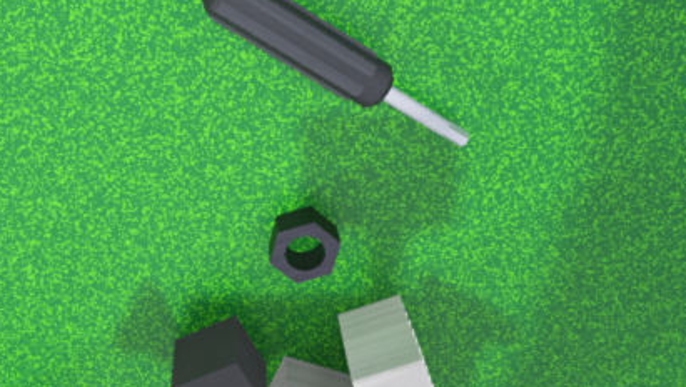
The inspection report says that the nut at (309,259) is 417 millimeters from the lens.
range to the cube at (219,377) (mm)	407
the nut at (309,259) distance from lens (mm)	417
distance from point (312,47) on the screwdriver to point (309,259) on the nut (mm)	129
